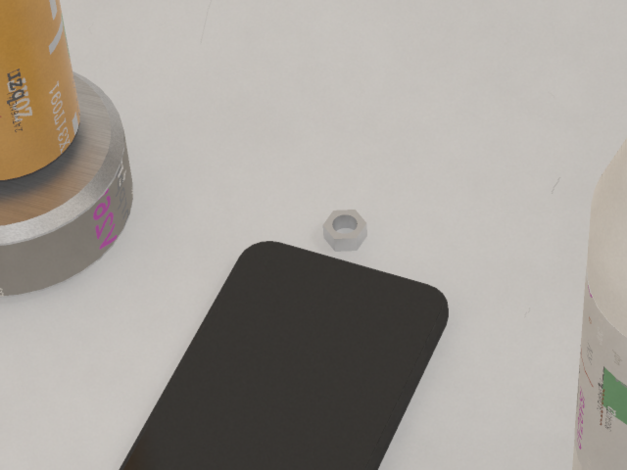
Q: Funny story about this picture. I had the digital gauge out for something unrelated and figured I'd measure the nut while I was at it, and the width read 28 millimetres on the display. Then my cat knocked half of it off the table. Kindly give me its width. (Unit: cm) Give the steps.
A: True size ~ 2.8 cm (from the question)
There's nothing to calculate: the width is 2.8 cm.
